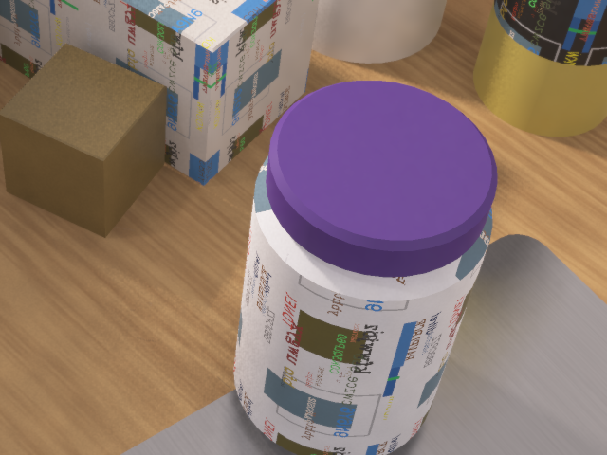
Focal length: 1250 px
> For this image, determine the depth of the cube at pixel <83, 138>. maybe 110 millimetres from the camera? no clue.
428 millimetres
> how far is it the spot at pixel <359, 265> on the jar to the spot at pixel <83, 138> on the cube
142 millimetres
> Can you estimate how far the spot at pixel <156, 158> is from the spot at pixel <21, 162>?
52 millimetres
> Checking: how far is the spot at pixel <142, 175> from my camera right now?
464 millimetres
